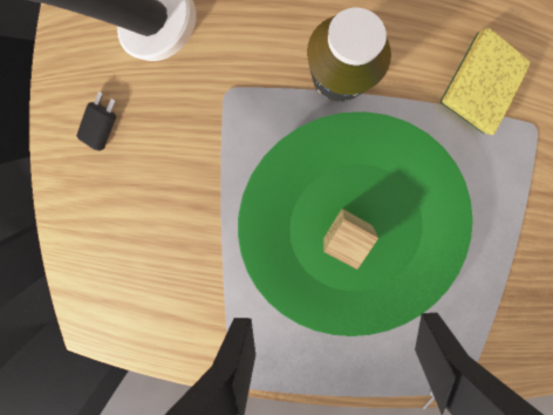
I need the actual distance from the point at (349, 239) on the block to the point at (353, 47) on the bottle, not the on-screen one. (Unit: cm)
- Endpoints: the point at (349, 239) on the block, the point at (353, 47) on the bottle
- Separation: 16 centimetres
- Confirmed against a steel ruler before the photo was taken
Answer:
16
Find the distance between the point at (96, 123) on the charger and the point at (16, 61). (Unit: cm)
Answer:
94.4
